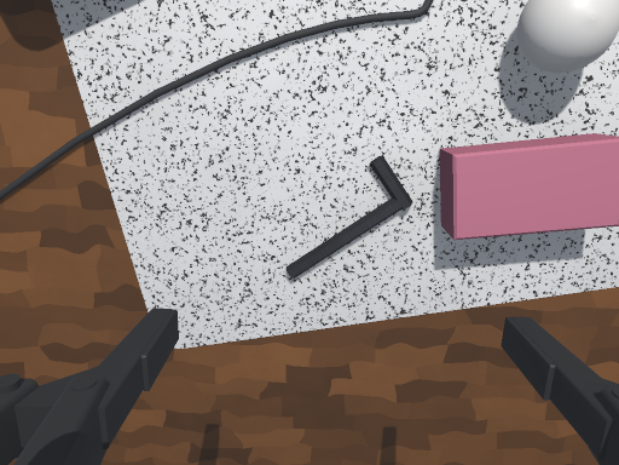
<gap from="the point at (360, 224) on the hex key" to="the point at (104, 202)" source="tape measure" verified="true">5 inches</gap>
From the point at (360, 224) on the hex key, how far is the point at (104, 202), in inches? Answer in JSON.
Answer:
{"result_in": 5}
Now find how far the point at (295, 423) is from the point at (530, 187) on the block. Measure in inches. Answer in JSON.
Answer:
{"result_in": 6.9}
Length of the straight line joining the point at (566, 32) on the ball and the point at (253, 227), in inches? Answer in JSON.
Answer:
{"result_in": 6}
